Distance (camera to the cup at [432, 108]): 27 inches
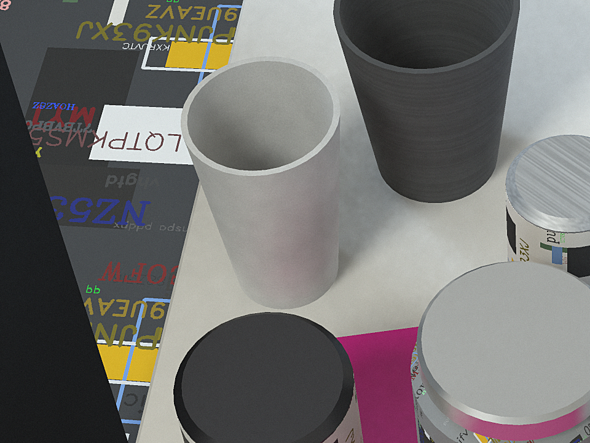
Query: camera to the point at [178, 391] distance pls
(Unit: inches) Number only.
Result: 23.4
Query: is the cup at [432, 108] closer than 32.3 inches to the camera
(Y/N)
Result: Y.
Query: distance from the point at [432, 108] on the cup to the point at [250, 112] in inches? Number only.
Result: 2.6
